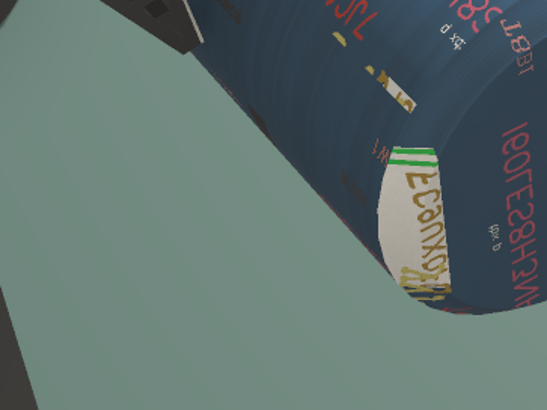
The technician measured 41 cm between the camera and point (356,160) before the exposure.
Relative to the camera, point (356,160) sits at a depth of 41 cm.
